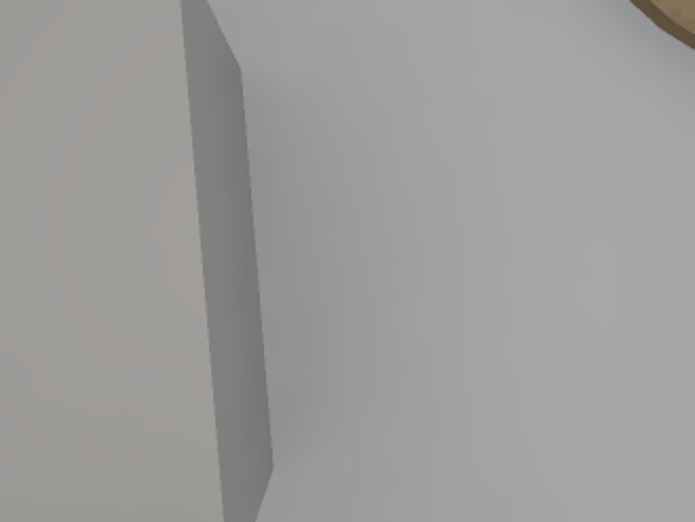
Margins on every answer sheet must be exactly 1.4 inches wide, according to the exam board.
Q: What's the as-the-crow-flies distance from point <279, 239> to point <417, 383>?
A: 0.9 inches
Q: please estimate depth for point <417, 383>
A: 4.7 inches
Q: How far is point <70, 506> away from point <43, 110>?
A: 1.1 inches
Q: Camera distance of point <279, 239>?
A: 4.7 inches
